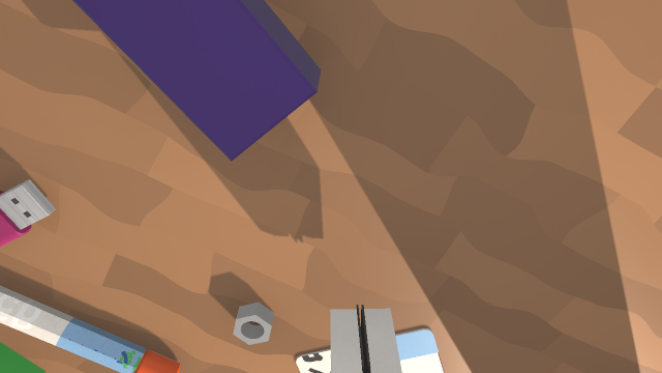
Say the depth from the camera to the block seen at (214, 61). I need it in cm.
10.4
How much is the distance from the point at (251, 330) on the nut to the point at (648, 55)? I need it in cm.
15.1
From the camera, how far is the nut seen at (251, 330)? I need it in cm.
16.9
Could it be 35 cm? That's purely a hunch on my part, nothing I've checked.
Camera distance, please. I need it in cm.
16.9
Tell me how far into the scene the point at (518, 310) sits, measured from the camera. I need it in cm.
16.6
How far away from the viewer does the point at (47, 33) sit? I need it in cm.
12.5
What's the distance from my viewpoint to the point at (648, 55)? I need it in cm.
12.4
